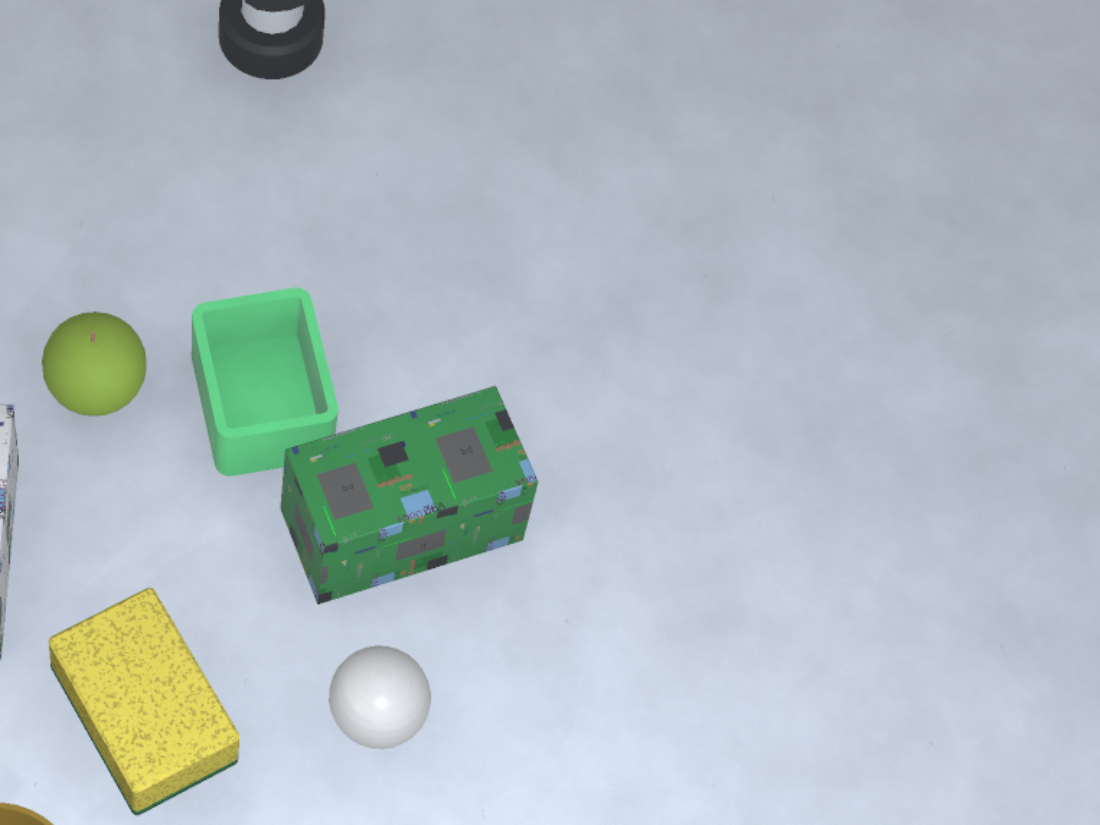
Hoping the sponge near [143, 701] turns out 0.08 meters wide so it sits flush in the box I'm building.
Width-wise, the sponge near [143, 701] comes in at 0.07 meters.
